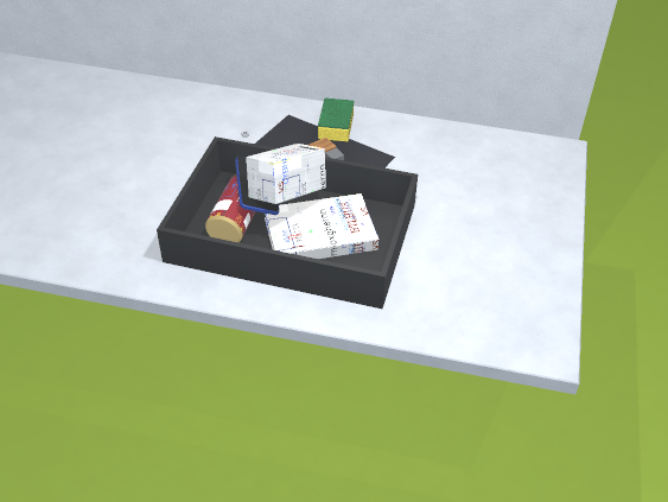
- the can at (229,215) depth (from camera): 1.39 meters
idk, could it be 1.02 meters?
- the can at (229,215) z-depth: 1.39 meters
